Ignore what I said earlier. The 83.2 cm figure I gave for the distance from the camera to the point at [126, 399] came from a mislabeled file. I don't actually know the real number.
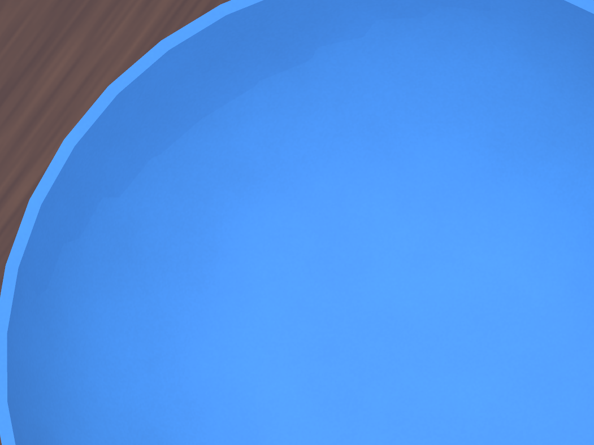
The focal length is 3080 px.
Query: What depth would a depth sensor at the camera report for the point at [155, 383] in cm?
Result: Around 73.1 cm.
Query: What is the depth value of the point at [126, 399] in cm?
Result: Around 72.5 cm.
